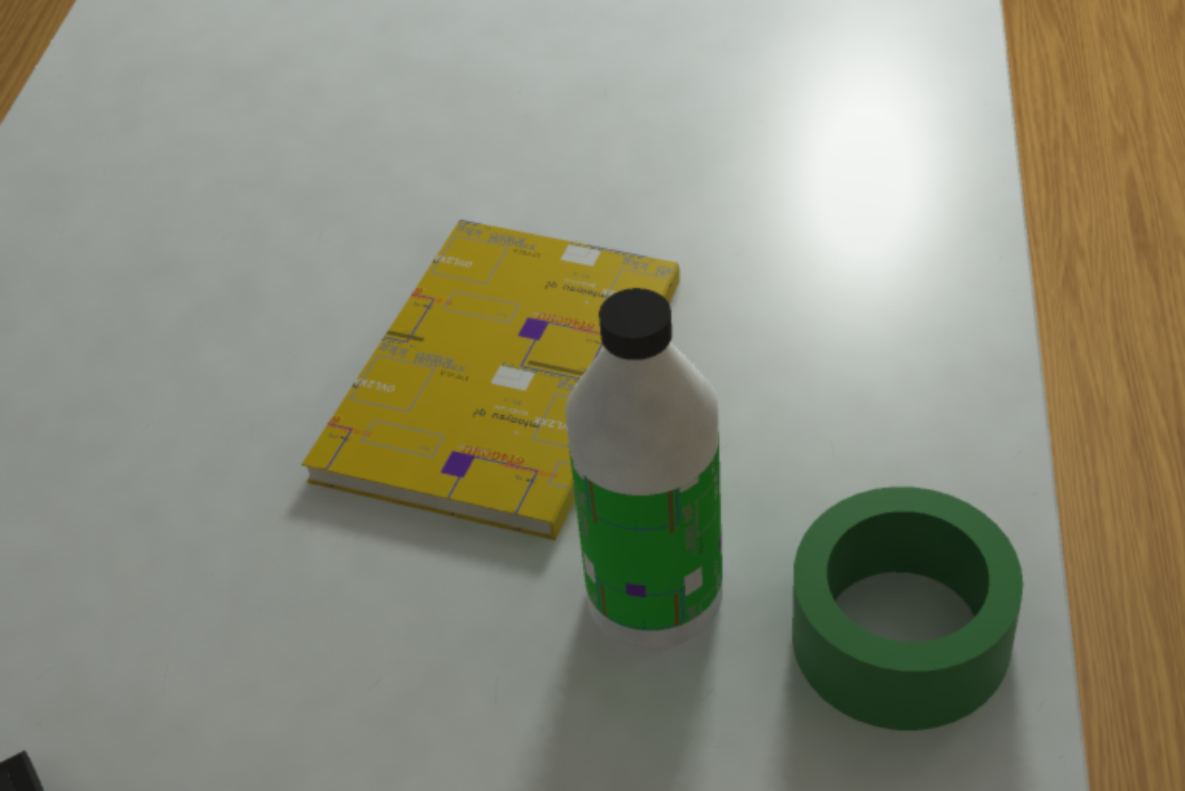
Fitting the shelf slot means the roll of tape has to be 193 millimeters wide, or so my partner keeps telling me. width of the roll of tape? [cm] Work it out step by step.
Distance ~ 76.0 cm
Opposite edges: (792, 608), (1020, 608)
Apparent size = 1020 - 792 = 228 px
Focal length ~ 1660 px
Actual size = distance * apparent size / focal length = 76.0 * 228 / 1660 = 10.4 cm
